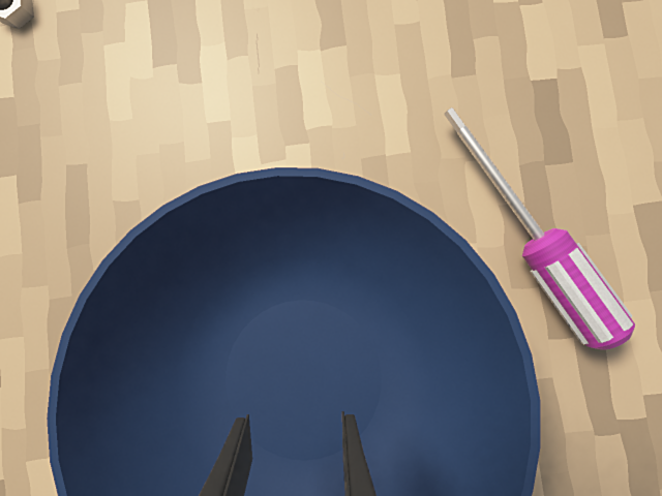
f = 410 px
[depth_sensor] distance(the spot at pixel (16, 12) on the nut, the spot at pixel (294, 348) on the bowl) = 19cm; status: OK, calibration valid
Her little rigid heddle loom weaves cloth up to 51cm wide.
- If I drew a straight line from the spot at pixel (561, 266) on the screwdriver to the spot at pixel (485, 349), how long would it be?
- 4.4cm
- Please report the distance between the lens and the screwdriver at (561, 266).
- 14.7cm
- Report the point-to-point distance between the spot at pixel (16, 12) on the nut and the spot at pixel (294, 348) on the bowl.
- 19cm
